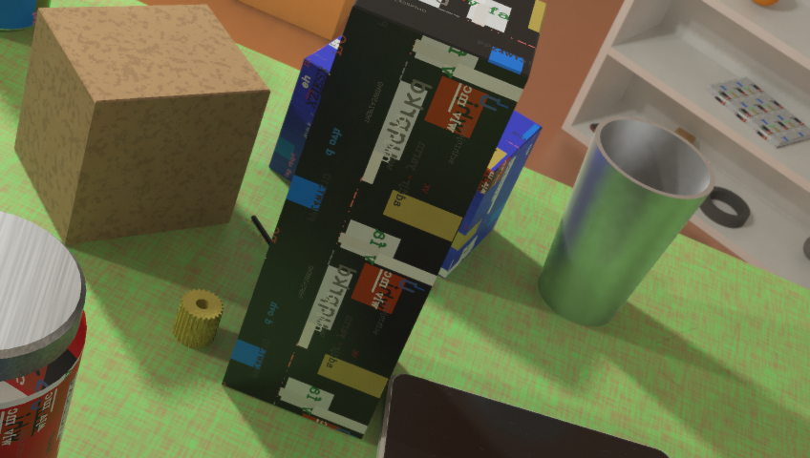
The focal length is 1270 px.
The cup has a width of 6 cm.
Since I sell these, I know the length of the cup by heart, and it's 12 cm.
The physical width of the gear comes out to 2 cm.
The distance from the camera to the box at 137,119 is 61 cm.
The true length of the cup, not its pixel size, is 12 cm.
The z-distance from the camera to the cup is 68 cm.
